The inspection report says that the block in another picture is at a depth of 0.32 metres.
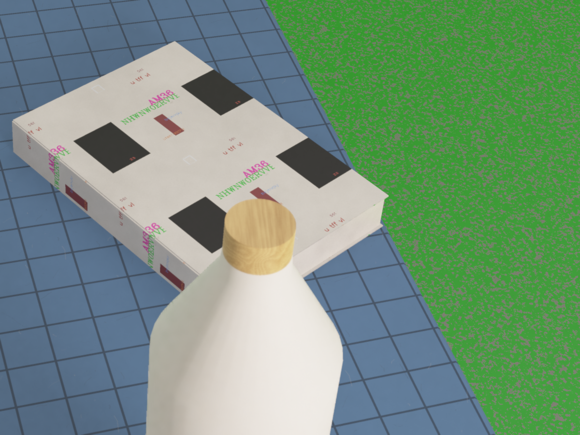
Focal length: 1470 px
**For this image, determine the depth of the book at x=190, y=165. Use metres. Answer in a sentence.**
The range from the camera to the book at x=190, y=165 is 1.06 metres.

